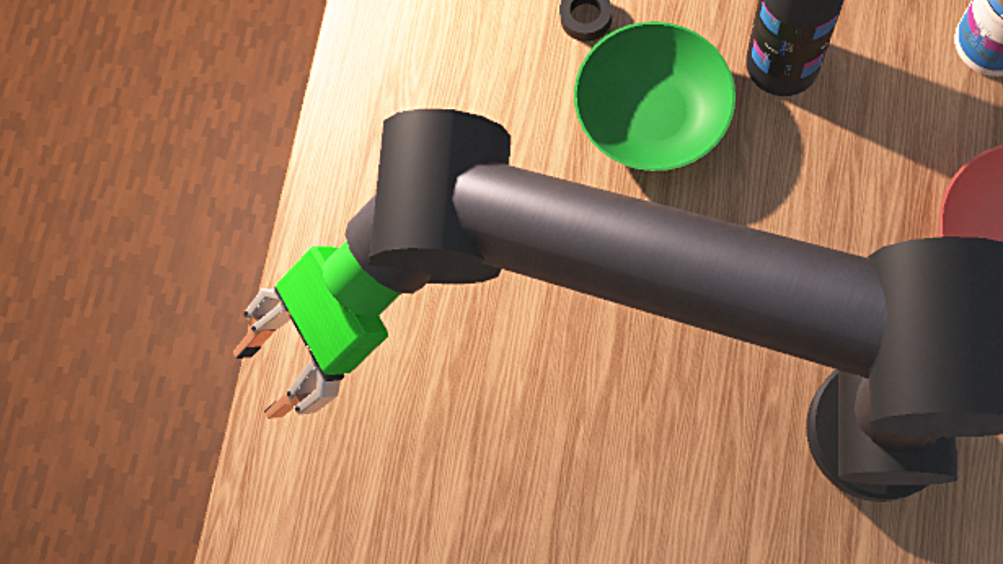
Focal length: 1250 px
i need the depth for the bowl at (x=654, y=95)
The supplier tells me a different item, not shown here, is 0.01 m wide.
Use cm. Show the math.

Actual span ~ 15.7 cm
Opposite edges: (574, 96), (734, 96)
Span in the image = 734 - 574 = 160 px
Depth = focal length * actual span / span in the image = 1250 * 15.7 / 160 = 122.7 cm
